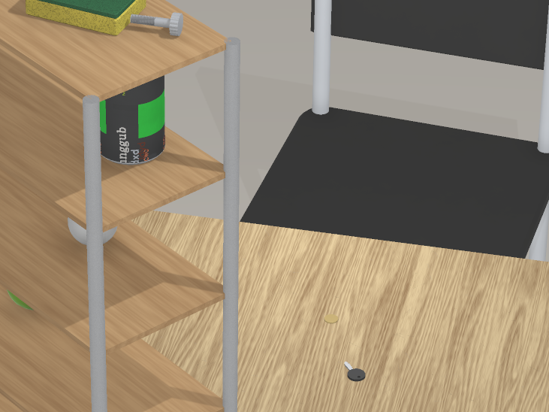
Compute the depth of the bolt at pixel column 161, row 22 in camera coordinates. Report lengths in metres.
2.82
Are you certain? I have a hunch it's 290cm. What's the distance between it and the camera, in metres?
2.82
